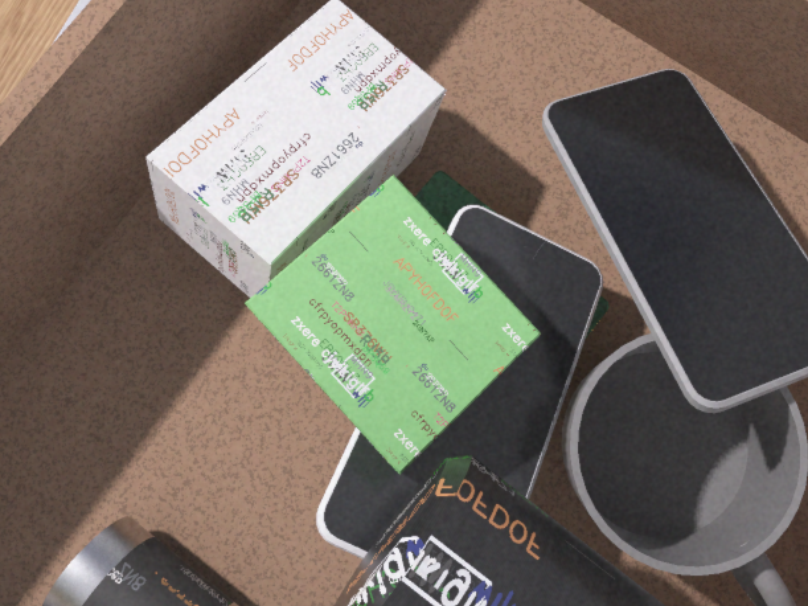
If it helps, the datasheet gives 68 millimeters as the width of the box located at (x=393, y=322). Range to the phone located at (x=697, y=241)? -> 301 millimeters
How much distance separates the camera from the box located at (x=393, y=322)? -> 279 millimeters
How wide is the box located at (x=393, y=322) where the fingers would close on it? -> 68 millimeters
